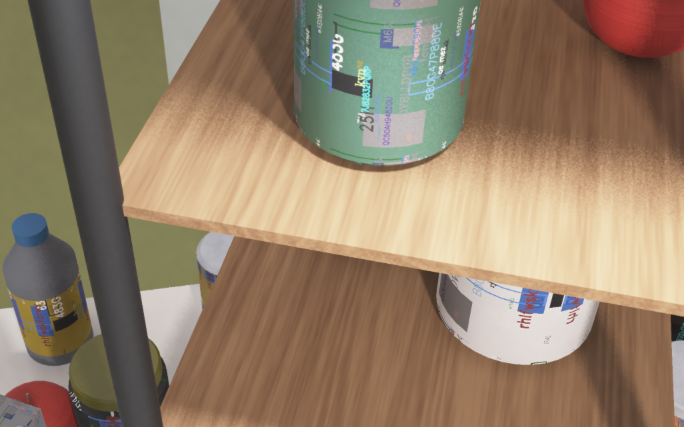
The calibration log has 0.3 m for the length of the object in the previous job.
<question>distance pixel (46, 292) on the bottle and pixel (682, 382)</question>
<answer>~0.56 m</answer>
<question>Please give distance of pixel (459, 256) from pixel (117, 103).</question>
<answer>~2.497 m</answer>
